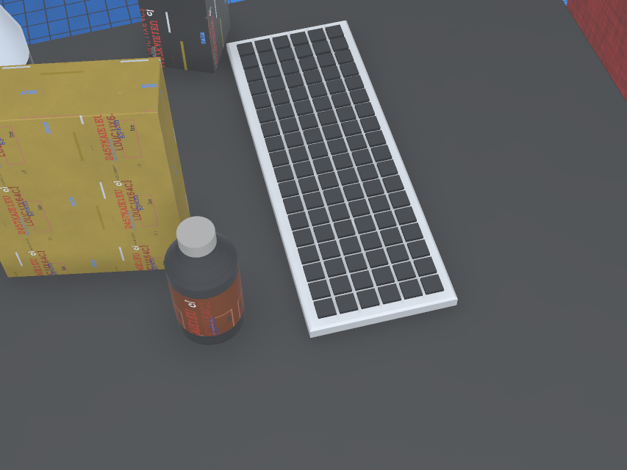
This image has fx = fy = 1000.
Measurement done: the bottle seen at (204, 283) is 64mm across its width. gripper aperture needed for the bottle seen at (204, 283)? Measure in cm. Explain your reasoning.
Physical span = 6.4 cm (your figure)
Answer: 6.4 cm
